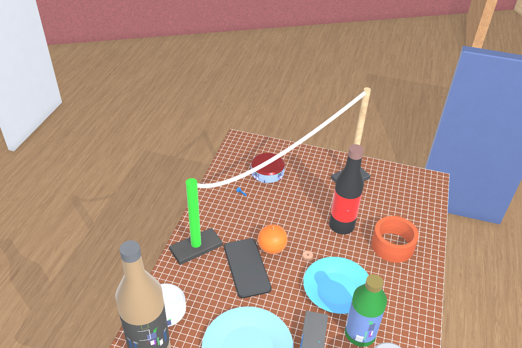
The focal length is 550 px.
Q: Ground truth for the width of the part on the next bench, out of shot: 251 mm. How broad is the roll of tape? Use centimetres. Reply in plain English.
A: Roughly 9.2cm.
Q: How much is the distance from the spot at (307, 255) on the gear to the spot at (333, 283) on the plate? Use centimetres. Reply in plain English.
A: The distance is about 8.7cm.
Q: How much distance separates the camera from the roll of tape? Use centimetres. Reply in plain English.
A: 125.5cm.
